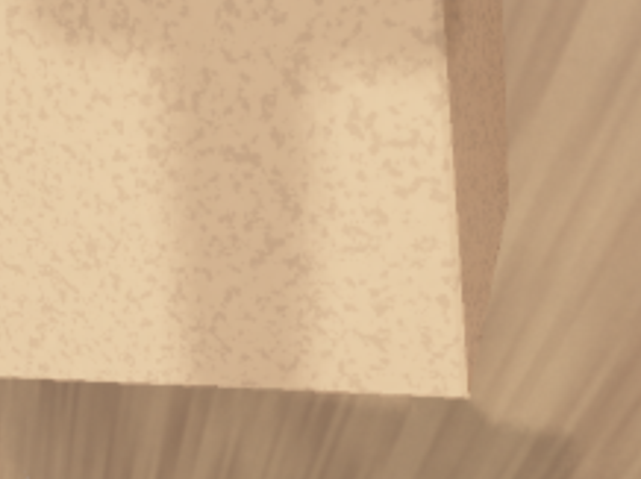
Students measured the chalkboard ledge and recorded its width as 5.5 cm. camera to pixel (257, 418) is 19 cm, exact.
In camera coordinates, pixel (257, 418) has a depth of 19 cm.
